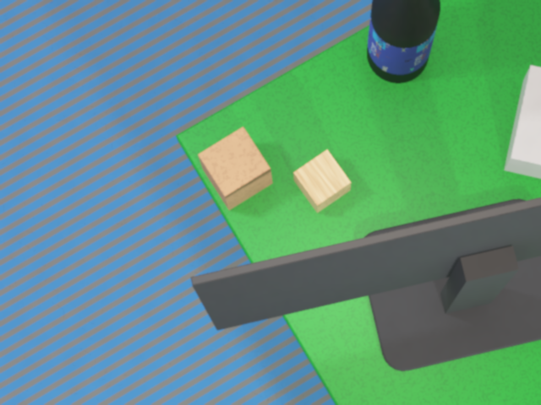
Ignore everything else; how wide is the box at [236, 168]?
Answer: Around 0.06 meters, I'd say.
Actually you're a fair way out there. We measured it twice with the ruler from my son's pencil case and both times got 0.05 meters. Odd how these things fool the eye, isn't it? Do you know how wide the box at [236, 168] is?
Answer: Using the given value, 0.05 meters.
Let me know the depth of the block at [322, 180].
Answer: Depth: 1.44 meters.
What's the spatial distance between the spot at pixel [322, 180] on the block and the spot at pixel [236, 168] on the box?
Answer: It comes to 0.08 meters.
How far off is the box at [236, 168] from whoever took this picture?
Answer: 1.41 meters from the camera.
